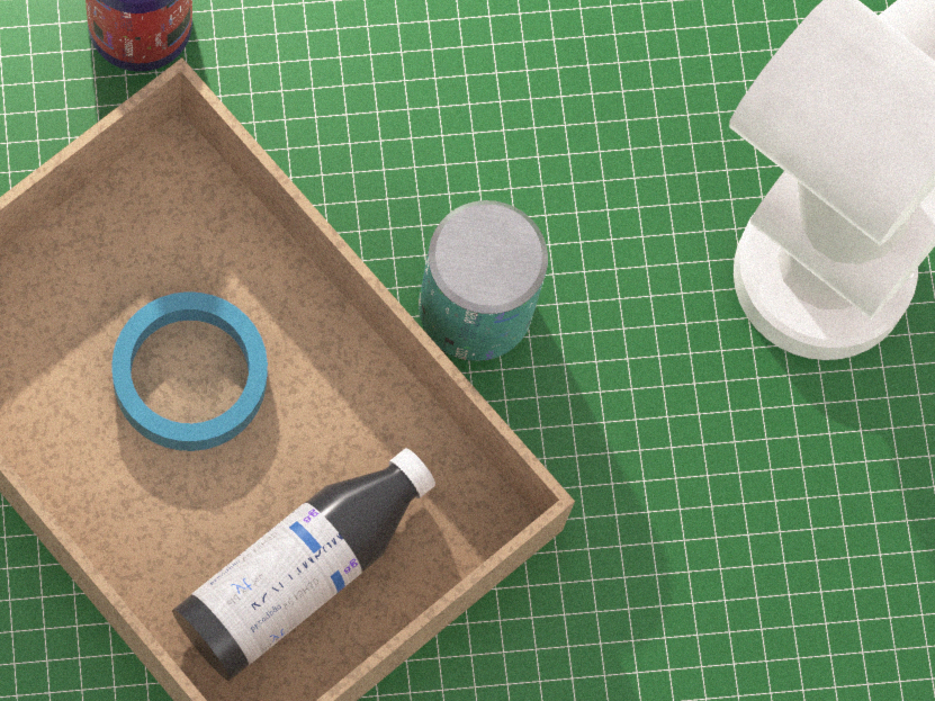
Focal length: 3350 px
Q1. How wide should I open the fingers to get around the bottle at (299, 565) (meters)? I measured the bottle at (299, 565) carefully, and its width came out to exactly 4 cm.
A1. 0.04 meters wide.

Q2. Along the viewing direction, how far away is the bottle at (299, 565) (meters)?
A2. The depth is 1.48 meters.

